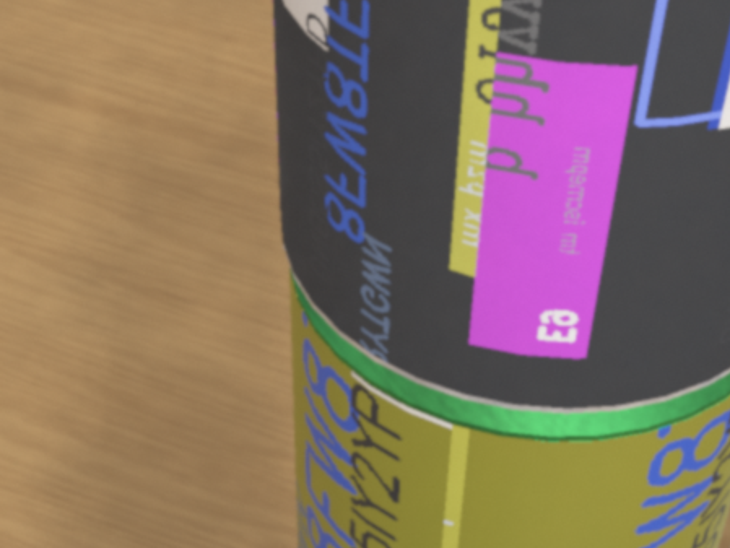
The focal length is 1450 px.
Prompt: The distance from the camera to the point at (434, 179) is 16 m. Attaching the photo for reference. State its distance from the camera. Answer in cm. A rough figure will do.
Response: 16 m can't be right. It looks like about 16cm.

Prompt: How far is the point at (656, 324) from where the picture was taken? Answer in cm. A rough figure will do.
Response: Around 17cm

